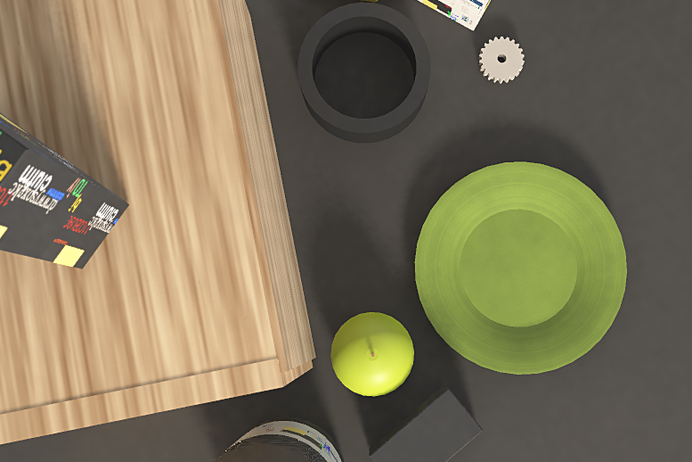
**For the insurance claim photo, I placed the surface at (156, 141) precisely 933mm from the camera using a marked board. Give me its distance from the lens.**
933mm

